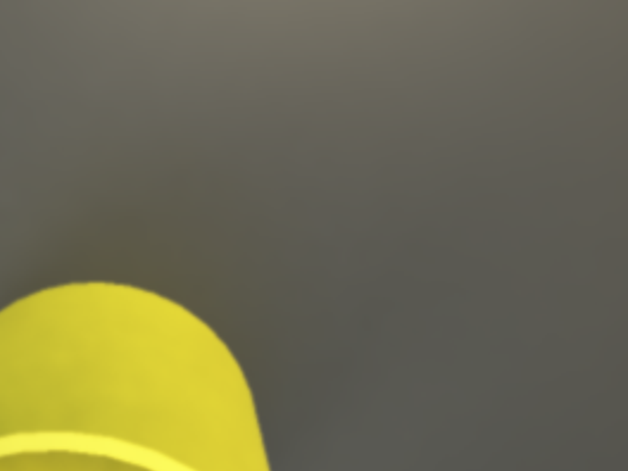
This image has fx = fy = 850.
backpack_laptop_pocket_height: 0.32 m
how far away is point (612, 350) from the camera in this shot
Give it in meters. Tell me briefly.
It's roughly 0.245 m from the lens.
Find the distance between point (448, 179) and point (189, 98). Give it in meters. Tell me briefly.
Straight line: 0.069 m.
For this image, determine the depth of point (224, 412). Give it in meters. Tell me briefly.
0.18 m from the camera.
